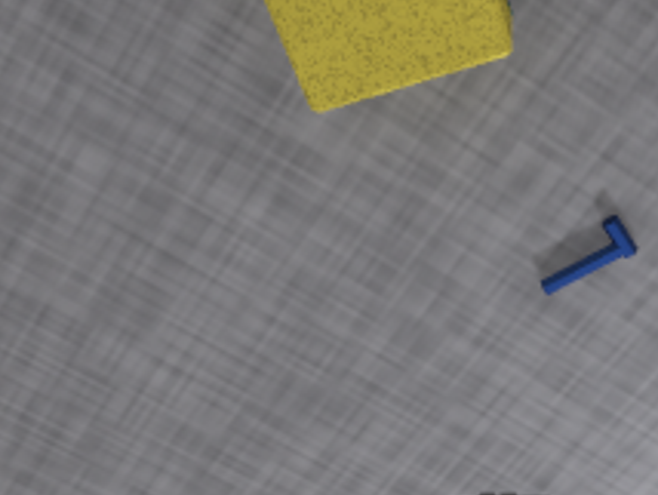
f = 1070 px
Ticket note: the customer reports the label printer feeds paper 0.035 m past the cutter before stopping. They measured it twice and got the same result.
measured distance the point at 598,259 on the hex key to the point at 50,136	0.21 m
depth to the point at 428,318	0.44 m
